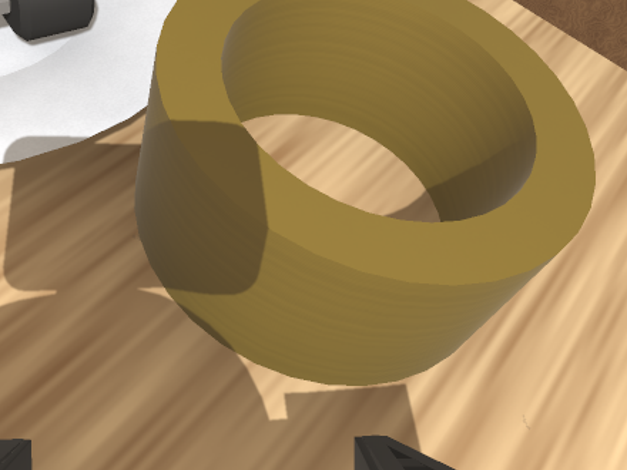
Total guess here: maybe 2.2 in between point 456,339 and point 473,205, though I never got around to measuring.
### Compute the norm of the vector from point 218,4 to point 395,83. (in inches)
~2.5 in

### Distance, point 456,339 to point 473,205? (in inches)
~1.7 in

